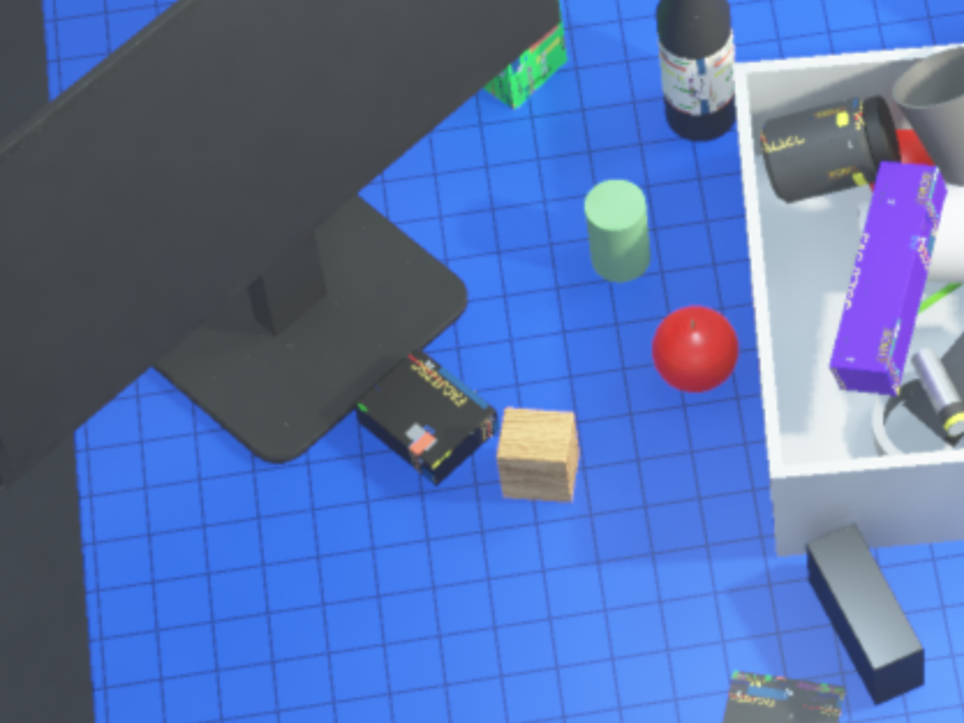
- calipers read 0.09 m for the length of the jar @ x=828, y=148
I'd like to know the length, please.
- The span of the jar @ x=828, y=148 along its longest direction is 0.09 m.
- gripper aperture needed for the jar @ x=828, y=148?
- The physical width of the jar @ x=828, y=148 comes out to 0.06 m.
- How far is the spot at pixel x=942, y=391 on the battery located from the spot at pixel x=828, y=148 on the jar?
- The segment joining the spot at pixel x=942, y=391 on the battery and the spot at pixel x=828, y=148 on the jar has a length of 0.19 m.
